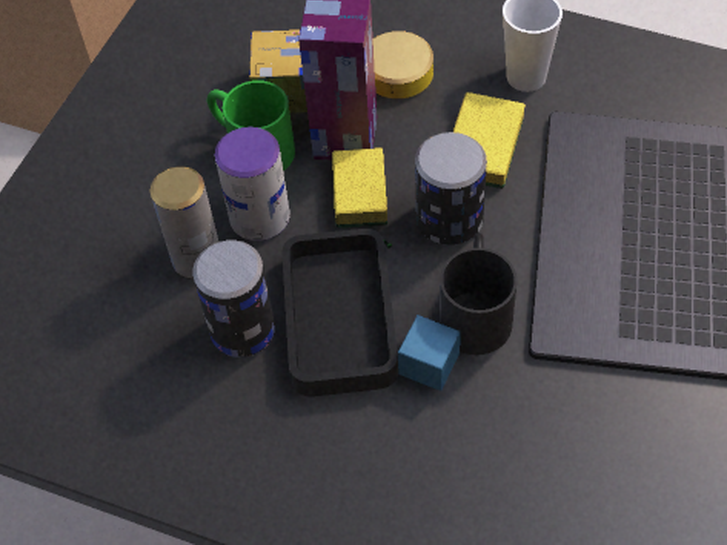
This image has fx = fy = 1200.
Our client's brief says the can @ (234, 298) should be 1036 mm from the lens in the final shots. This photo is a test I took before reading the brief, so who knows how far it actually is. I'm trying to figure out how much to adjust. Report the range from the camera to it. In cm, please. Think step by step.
True span ≈ 6.4 cm
Edge pixels: (202, 305), (268, 292)
Apparent span = √((268 − 202)² + (305 − 292)²) = 67 px
Distance from the camera = focal length × true span / apparent span = 1200 × 6.4 / 67 = 114.6 cm
